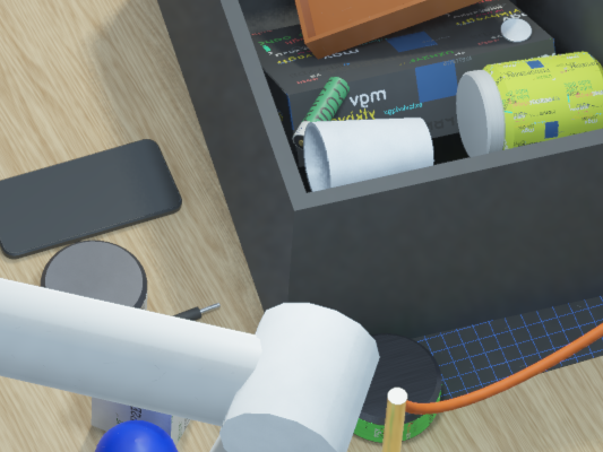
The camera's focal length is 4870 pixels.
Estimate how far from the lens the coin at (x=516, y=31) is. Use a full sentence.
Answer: The distance from the camera to the coin at (x=516, y=31) is 3.84 metres.
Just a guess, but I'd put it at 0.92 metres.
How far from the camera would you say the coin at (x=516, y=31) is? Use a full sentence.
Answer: The depth of the coin at (x=516, y=31) is 3.84 metres.
